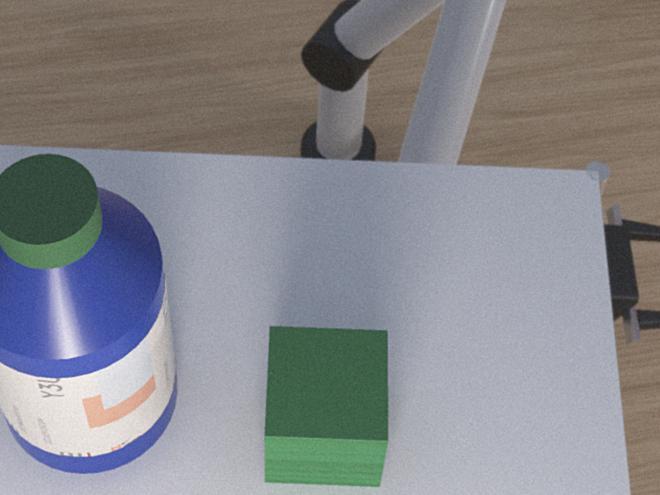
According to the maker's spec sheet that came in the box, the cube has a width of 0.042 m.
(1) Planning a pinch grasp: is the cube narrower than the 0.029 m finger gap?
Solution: No.
